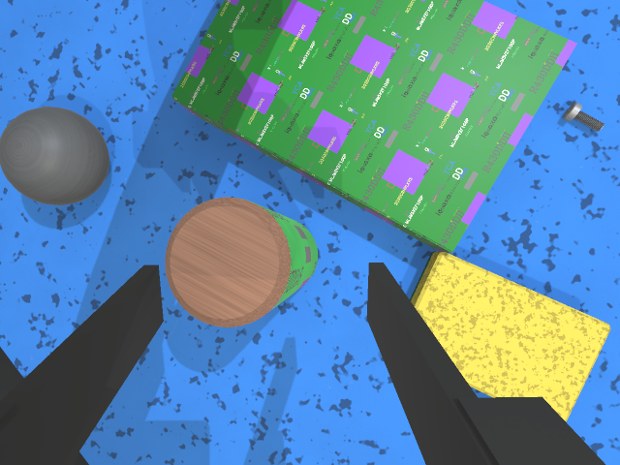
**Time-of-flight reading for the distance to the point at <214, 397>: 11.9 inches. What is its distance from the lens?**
11.9 inches

